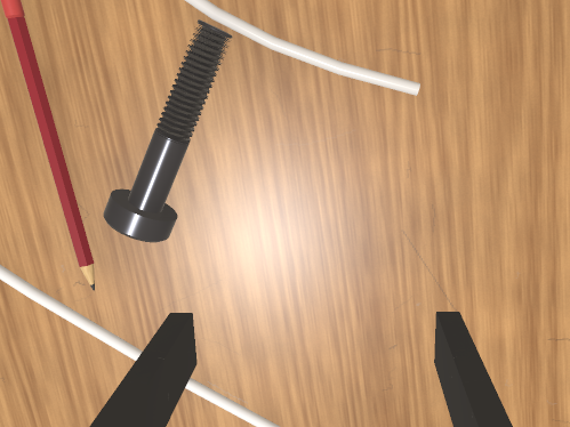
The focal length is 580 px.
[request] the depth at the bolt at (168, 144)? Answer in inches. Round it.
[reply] Approximately 10 in
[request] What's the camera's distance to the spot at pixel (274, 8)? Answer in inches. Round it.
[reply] Approximately 10 in
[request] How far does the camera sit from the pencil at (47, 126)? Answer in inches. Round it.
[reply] Approximately 11 in
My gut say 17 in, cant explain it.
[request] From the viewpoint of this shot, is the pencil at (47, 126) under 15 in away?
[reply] Yes
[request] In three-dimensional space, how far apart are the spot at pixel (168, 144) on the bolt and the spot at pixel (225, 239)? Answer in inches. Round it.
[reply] Approximately 2 in
